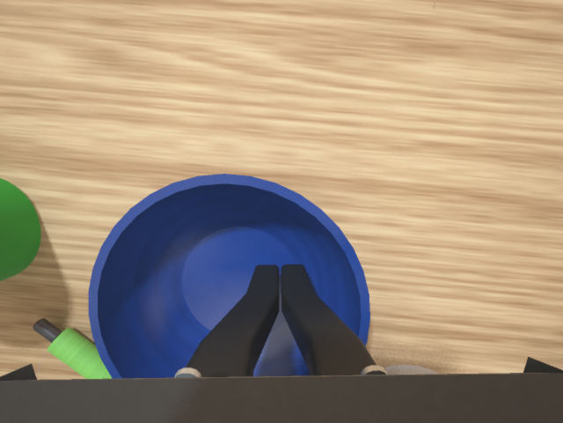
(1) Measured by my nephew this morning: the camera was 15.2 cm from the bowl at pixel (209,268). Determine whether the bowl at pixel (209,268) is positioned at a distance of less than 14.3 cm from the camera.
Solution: no
